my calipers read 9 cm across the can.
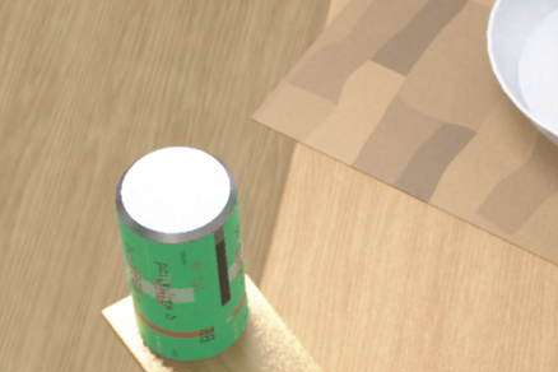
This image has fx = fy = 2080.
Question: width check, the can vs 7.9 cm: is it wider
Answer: yes

